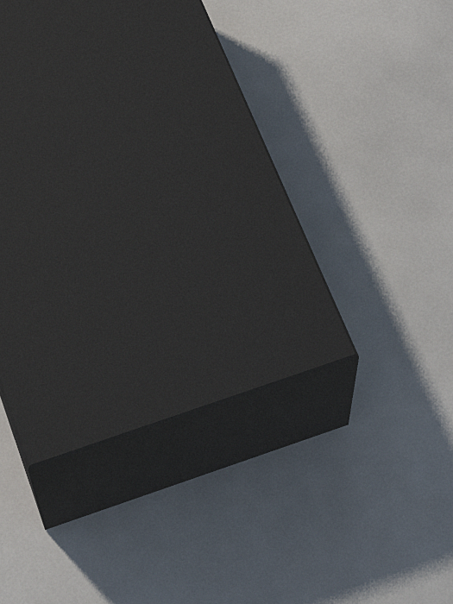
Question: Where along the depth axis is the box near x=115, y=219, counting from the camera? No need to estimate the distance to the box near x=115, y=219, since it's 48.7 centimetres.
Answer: The camera sees the box near x=115, y=219 at a depth of 48.7 centimetres.

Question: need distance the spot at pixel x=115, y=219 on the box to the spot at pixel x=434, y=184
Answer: Measured point to point, the spot at pixel x=115, y=219 on the box and the spot at pixel x=434, y=184 are 11.3 centimetres apart.

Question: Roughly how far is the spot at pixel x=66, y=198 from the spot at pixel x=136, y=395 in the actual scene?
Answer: Measured point to point, the spot at pixel x=66, y=198 and the spot at pixel x=136, y=395 are 6.2 centimetres apart.

